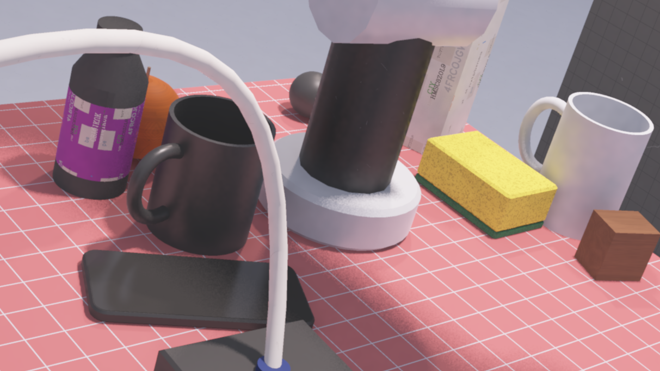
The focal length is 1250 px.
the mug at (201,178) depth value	0.811 m
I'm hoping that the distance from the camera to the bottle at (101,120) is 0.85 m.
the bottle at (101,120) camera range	0.835 m
